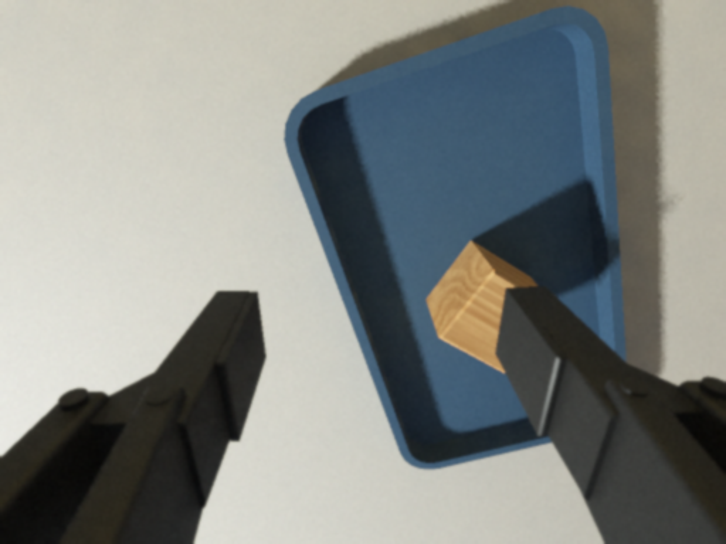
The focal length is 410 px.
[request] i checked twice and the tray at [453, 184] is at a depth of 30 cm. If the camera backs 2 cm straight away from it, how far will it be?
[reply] 32 cm
